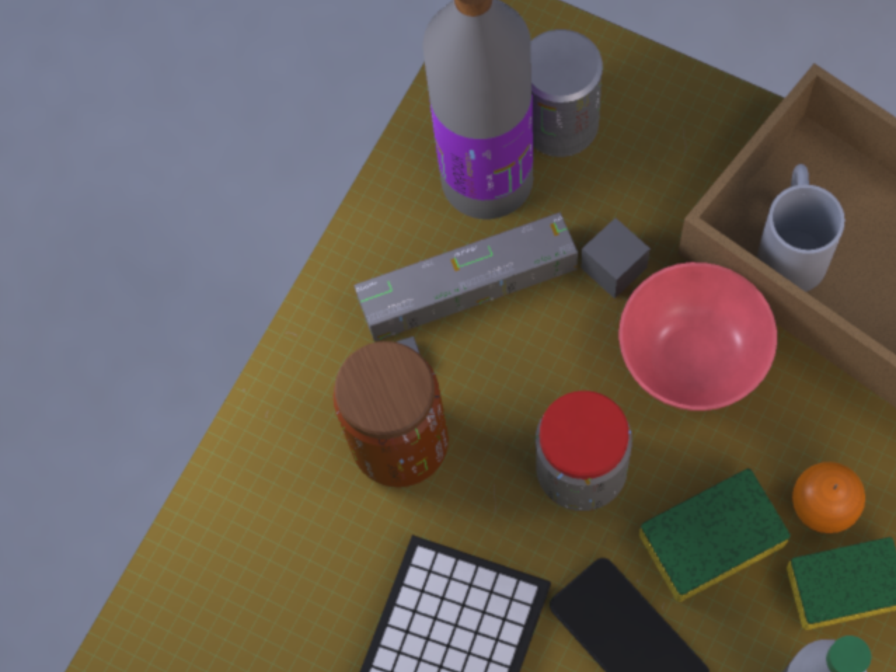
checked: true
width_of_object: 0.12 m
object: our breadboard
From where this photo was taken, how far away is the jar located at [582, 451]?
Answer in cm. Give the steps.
Physical size ≈ 7.9 cm
Opposite edges: (536, 450), (630, 450)
Size in pixels = 630 - 536 = 94 px
Focal length ≈ 1600 px
Distance = focal length * physical size / size in pixels = 1600 * 7.9 / 94 = 134.5 cm
